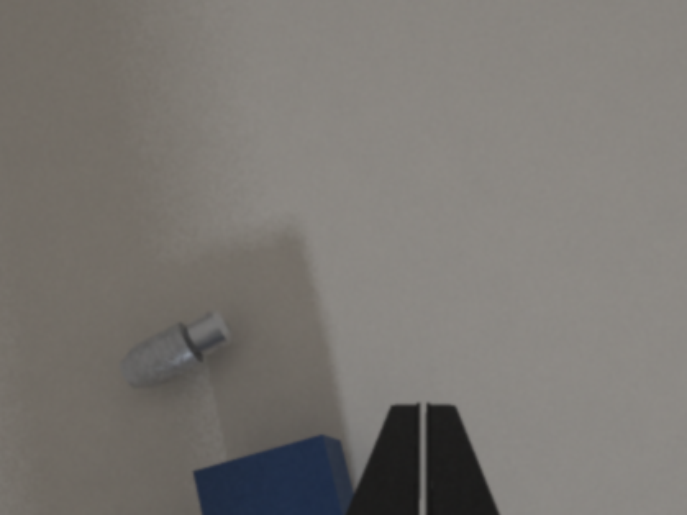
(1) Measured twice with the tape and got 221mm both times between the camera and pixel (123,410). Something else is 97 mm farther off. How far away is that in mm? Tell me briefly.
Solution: That comes to 318 mm.
